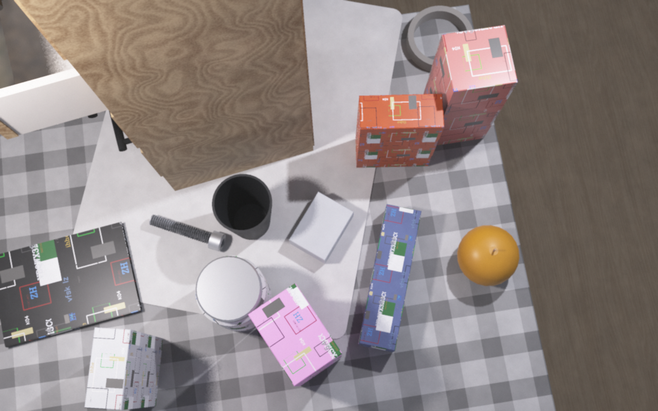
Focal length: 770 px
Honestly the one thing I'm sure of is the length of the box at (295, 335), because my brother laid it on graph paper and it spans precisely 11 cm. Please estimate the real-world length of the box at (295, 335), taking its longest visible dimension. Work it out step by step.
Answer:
Actual size: about 11.0 cm (your figure)
There's nothing to calculate: the length is 11.0 cm.
